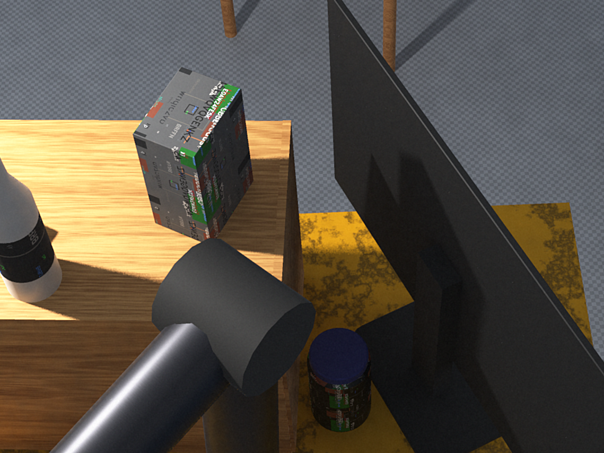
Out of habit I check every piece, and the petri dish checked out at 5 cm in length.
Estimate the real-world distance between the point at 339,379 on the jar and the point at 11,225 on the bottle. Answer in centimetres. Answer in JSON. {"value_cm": 46}
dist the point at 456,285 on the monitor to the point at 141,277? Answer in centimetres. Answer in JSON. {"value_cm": 35}
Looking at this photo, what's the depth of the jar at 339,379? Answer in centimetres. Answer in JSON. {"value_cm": 148}
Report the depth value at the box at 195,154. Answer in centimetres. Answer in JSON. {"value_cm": 123}
